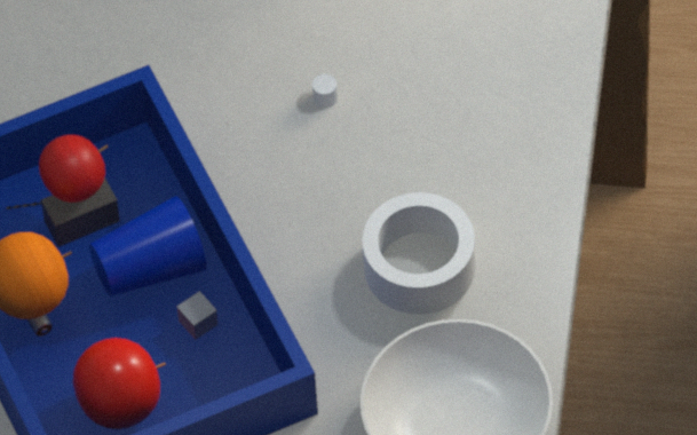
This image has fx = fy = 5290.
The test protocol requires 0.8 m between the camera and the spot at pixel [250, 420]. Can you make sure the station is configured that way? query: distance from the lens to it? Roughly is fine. 4.9 m
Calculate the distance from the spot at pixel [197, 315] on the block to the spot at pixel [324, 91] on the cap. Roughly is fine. 0.3 m
